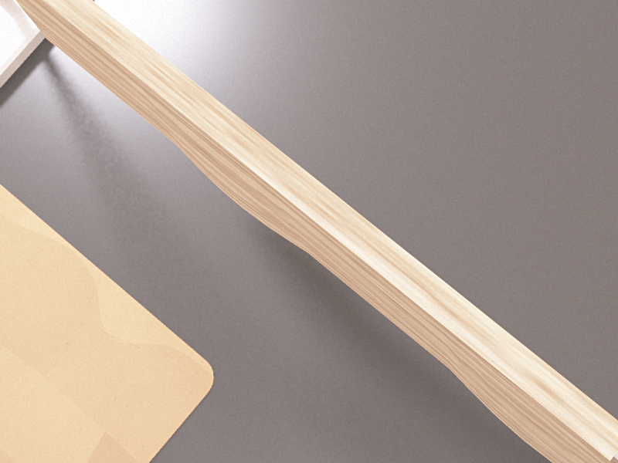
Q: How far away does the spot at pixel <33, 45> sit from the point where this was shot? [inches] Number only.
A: 32.8
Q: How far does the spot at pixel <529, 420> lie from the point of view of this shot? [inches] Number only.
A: 21.1
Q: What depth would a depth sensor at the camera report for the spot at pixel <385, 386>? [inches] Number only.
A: 29.4
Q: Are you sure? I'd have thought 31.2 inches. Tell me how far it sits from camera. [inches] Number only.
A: 29.4
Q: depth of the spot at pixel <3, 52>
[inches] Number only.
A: 32.6
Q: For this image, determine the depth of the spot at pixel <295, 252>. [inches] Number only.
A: 30.5
